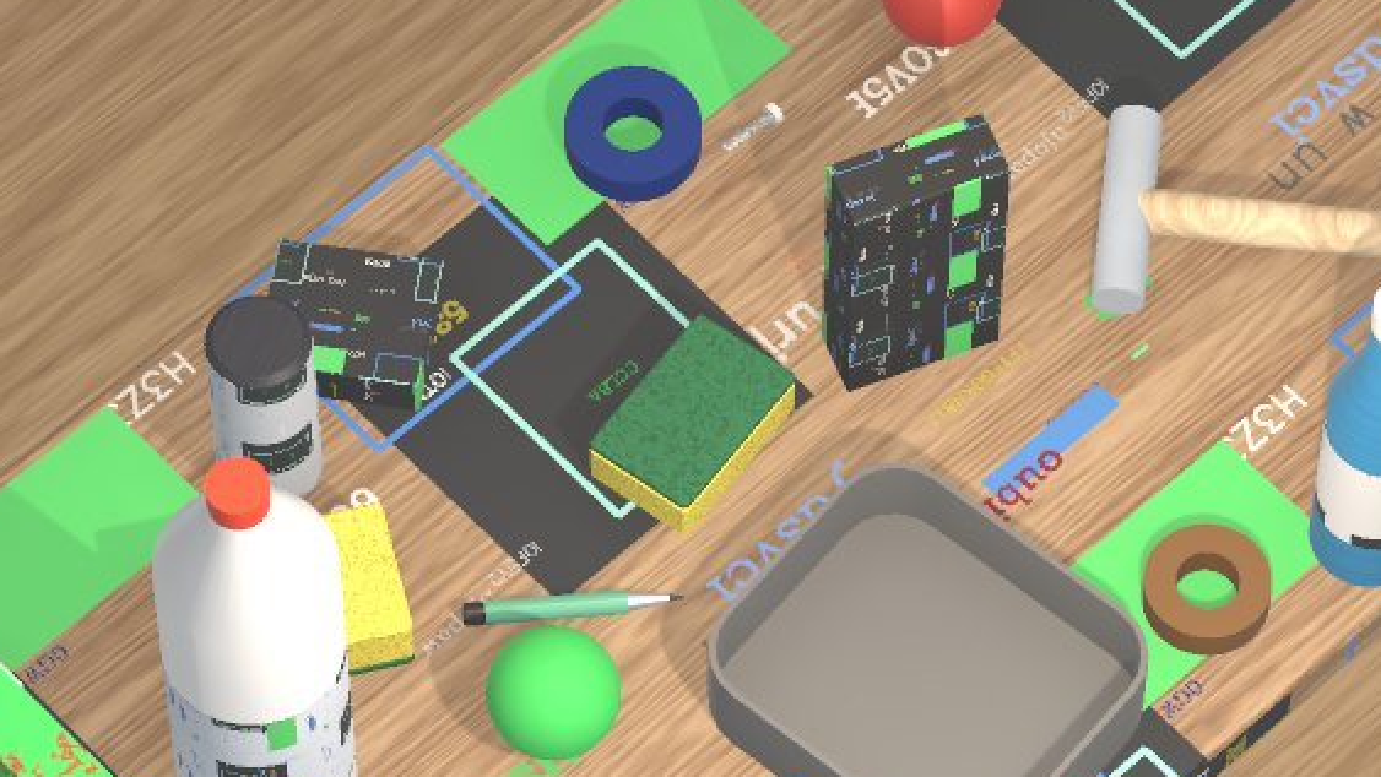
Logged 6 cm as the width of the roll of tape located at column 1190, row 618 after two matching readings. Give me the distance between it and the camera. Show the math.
Actual size ≈ 6.0 cm, as given
Endpoints: (1141, 589), (1271, 589)
Apparent size = 1271 − 1141 = 130 px
Focal length ≈ 7820 px
Distance from the camera = focal length × actual size ÷ apparent size = 7820 × 6.0 ÷ 130 = 360.9 cm
